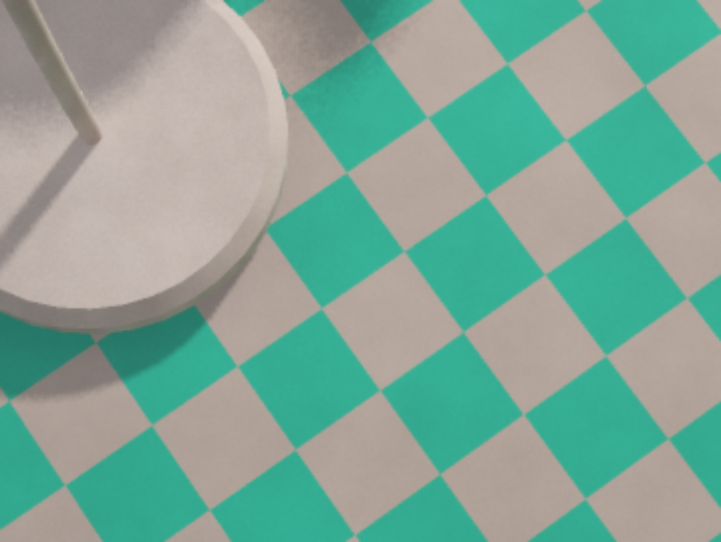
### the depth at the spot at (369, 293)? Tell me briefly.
Around 0.504 m.

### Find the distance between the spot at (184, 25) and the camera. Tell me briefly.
The spot at (184, 25) sits about 0.507 m away.

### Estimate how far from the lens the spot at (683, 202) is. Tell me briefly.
Approximately 0.509 m.

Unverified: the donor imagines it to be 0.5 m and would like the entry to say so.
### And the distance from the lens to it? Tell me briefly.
Close to 0.509 m.

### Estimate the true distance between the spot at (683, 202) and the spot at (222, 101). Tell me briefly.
It comes to 0.147 m.

